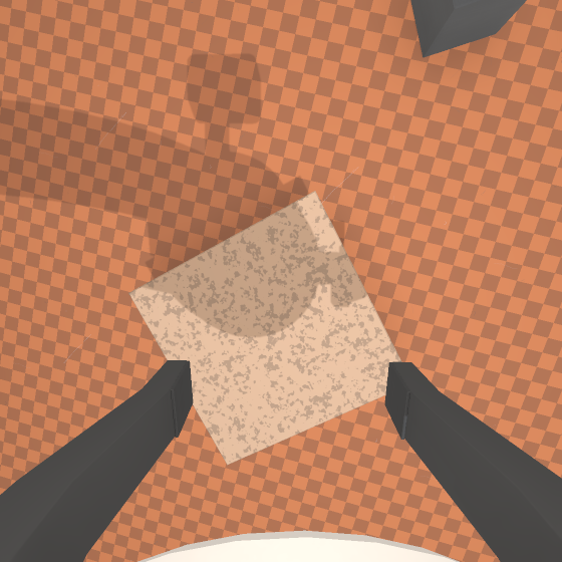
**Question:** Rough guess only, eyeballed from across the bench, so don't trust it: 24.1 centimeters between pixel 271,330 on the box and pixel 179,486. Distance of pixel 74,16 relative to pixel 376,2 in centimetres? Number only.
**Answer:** 23.7

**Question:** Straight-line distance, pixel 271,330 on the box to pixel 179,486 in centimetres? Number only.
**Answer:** 20.6

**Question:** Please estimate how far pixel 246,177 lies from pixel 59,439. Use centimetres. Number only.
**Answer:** 30.5

